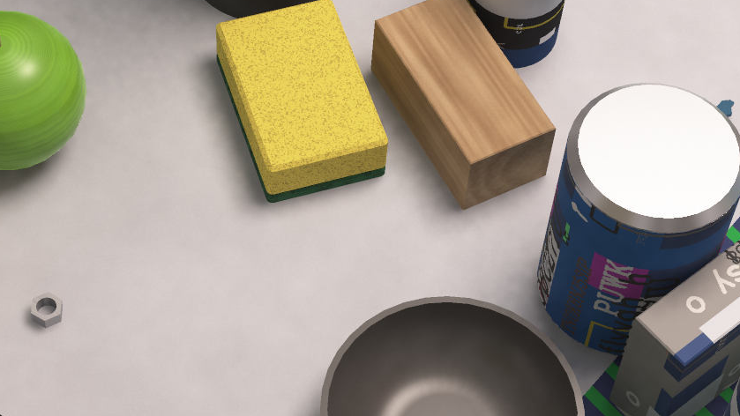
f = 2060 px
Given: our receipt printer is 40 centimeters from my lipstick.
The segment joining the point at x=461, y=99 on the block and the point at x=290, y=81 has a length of 8 centimeters.
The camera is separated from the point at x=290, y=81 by 95 centimeters.
